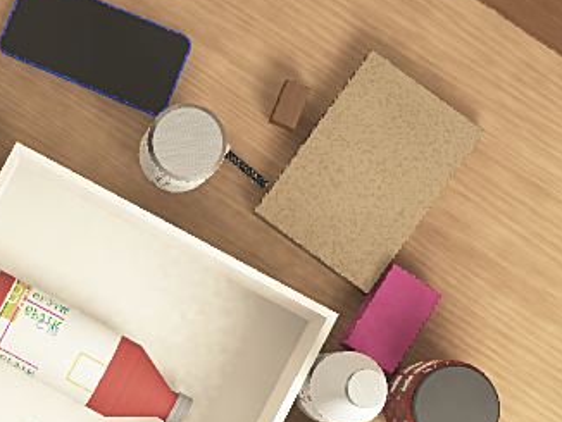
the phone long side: 0.16m
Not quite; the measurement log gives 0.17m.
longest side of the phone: 0.17m
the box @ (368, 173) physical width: 0.13m
